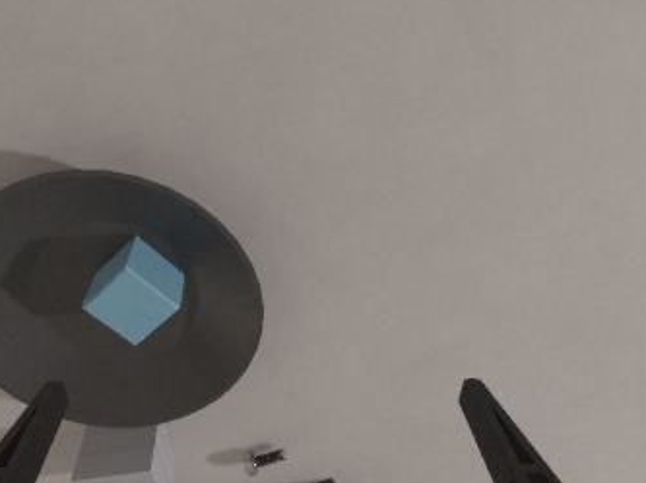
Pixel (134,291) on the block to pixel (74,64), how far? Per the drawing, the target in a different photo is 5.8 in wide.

~3.9 in.

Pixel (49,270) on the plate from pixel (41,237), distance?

~0.8 in.

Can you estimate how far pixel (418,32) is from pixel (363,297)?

~5.3 in.

